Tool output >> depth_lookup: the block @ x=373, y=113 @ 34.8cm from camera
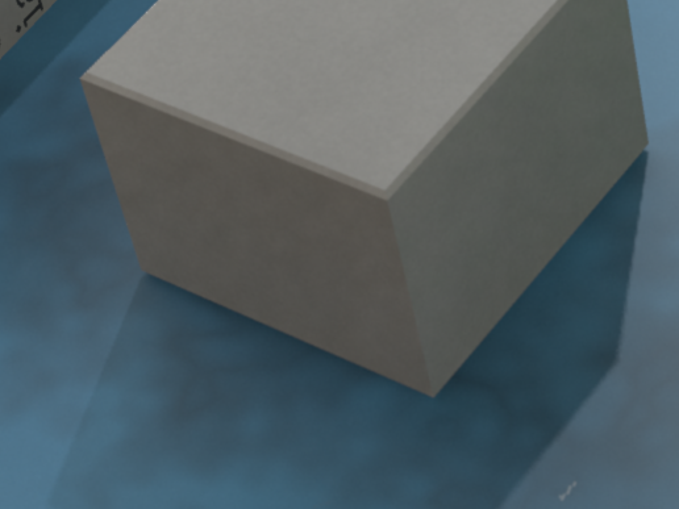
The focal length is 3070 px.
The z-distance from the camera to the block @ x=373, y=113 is 34.8cm.
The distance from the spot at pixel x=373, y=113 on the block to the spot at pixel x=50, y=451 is 5.9cm.
